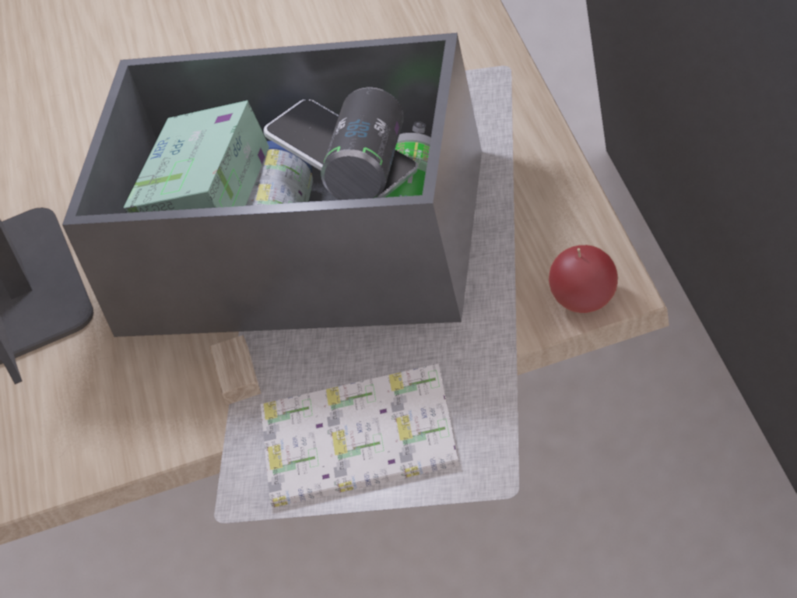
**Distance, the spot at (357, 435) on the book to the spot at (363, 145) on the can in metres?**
Around 0.29 m

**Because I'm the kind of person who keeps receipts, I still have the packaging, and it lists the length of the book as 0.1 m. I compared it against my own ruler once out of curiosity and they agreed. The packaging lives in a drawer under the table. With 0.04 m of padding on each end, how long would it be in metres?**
0.18 m

